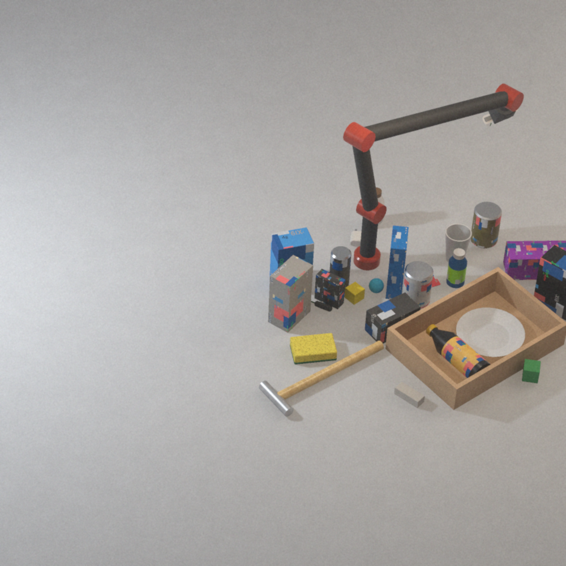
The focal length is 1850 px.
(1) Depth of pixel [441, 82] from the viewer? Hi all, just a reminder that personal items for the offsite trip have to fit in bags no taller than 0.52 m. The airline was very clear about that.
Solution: 5.51 m
